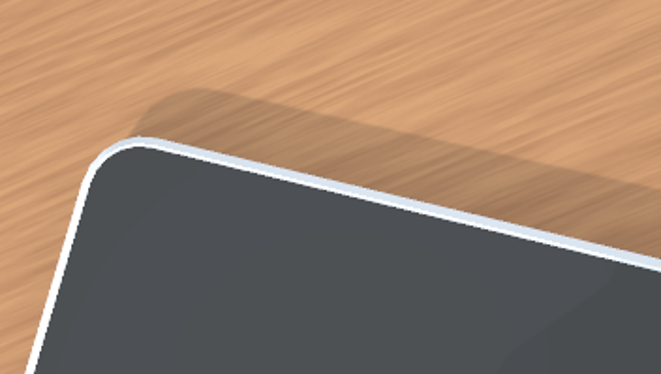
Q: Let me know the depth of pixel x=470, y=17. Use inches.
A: 6
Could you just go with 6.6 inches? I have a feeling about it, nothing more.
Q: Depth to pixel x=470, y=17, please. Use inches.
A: 6
